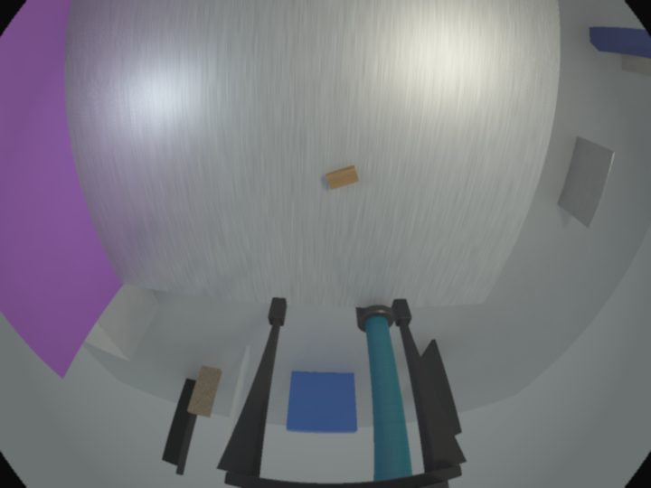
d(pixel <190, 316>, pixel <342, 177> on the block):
1.8m
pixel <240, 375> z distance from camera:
1.53m
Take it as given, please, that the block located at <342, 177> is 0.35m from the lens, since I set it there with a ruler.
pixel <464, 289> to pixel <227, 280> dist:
0.55m
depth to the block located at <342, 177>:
0.35m
